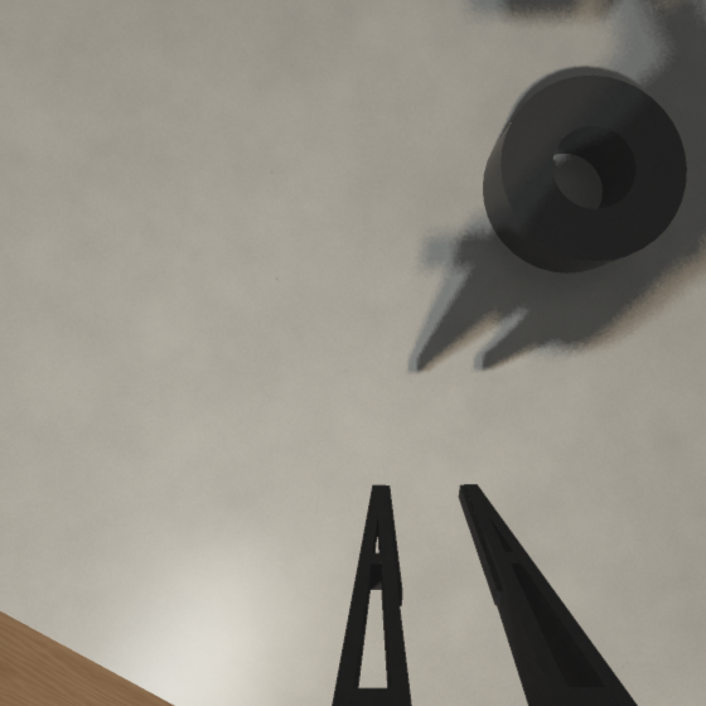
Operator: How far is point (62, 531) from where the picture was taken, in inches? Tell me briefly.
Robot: Depth: 6.1 inches.
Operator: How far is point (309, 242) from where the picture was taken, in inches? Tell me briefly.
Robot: About 6.3 inches from the camera.
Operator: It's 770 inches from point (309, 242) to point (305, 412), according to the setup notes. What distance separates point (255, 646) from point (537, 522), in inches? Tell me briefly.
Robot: Around 4.9 inches, point to point.
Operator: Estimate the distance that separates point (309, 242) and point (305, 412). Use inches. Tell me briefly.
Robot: About 2.8 inches, going by the photo. Is 770 inches a typo?
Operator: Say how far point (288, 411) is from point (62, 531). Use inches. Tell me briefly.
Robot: That's roughly 4 inches.
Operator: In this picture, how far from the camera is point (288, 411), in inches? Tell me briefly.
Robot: 6.2 inches, roughly.
